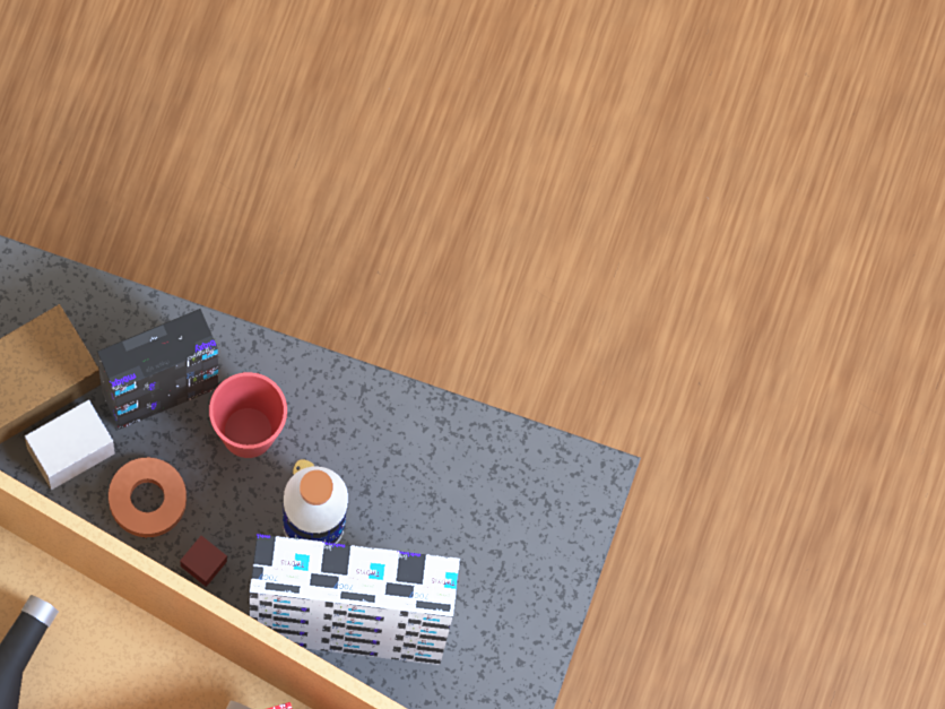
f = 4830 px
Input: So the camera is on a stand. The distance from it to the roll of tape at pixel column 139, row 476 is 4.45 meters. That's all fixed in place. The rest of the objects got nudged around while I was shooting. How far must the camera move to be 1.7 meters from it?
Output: 2.75 meters
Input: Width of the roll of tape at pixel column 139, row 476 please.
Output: 0.07 meters
